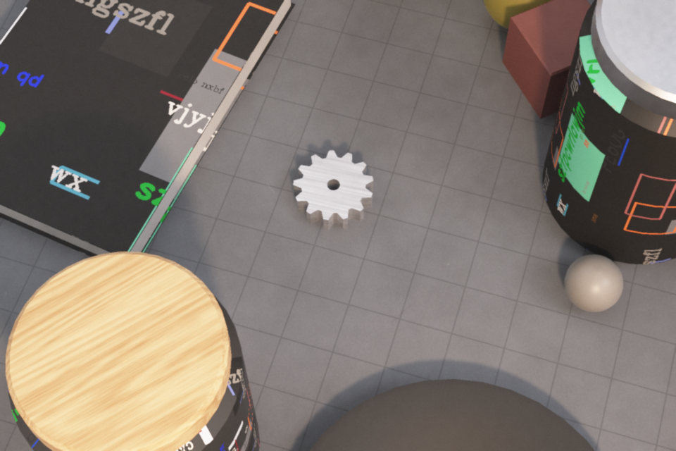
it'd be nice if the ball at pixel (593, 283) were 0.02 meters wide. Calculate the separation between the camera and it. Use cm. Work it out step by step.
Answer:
True size ≈ 2.7 cm
Edge pixels: (564, 283), (622, 283)
Size in pixels = 622 - 564 = 58 px
Focal length ≈ 1210 px
Depth = focal length · true size / size in pixels = 1210 · 2.7 / 58 = 56.3 cm
